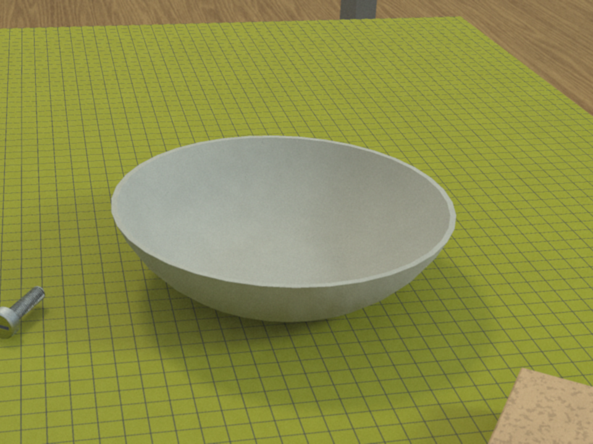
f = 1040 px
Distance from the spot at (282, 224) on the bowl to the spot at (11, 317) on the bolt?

Around 7.1 in.

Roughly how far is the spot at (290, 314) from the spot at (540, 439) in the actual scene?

roughly 5.3 in

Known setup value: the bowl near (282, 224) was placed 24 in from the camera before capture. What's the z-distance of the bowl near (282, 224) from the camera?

The stated value is 24 in.

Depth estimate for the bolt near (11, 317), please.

19.5 in from the camera.

